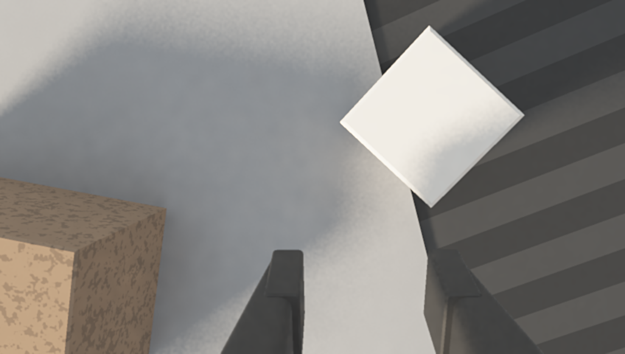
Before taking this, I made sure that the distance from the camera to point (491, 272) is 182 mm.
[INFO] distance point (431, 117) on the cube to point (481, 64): 48 mm
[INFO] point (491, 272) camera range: 182 mm
